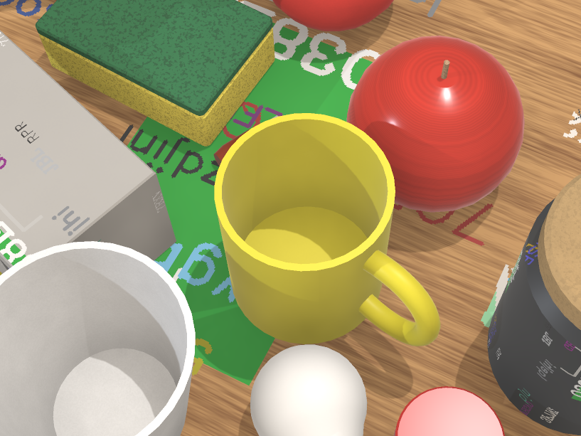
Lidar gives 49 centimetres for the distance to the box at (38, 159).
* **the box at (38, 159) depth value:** 49 centimetres.
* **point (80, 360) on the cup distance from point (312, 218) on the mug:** 15 centimetres.
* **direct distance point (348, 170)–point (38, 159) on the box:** 16 centimetres.
